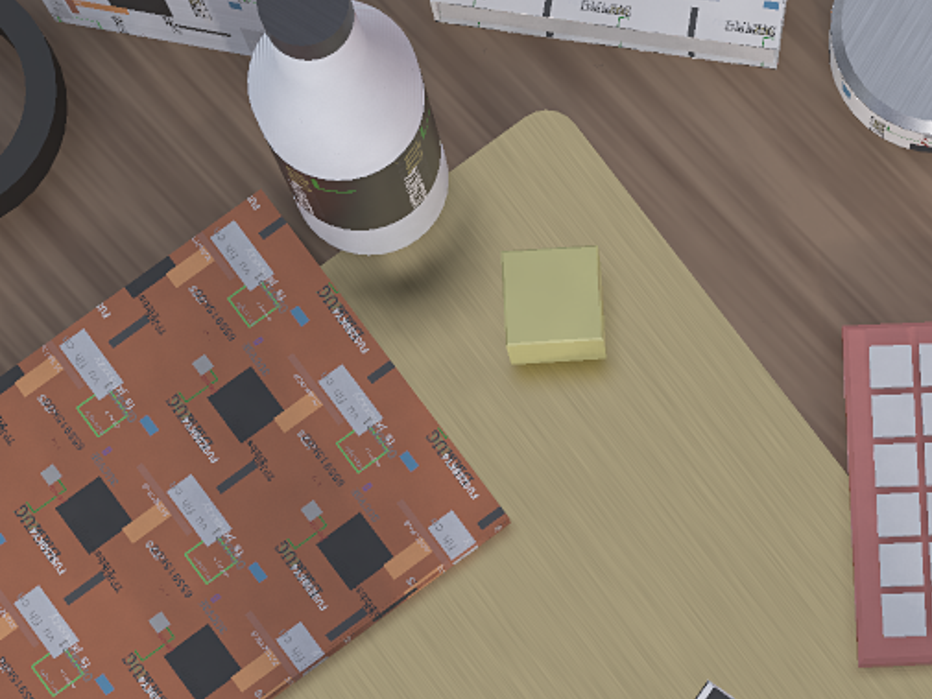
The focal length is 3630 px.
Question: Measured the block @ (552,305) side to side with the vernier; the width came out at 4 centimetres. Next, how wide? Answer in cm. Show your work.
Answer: Physical size = 4.0 cm, as given
So the width is 4.0 cm.
